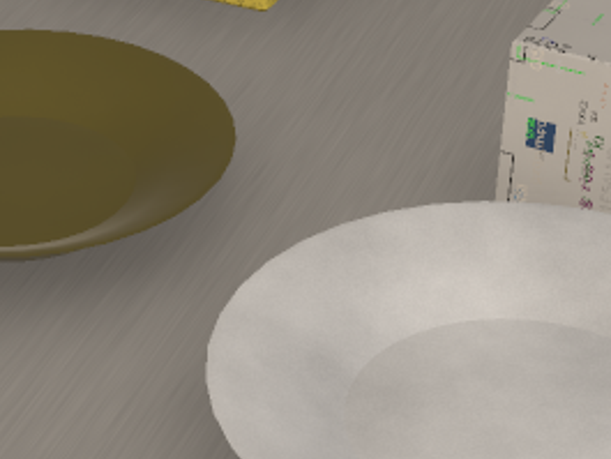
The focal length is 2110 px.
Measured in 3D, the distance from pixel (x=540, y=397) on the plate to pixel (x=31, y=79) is 23.4 cm.
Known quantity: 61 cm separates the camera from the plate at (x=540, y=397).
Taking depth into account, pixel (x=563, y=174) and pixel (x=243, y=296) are 11.7 cm apart.
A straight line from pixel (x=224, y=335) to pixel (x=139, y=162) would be 12.7 cm long.
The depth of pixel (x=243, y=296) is 61.7 cm.
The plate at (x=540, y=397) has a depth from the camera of 61 cm.
